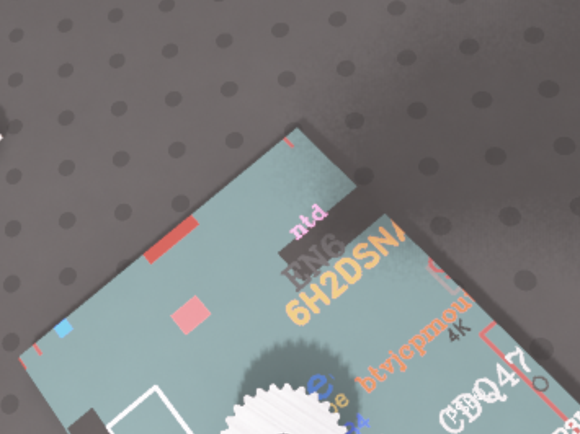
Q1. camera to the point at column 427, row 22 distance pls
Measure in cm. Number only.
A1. 24.8

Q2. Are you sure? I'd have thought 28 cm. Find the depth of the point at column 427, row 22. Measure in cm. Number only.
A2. 24.8

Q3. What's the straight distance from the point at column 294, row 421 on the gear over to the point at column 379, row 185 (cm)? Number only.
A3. 10.1

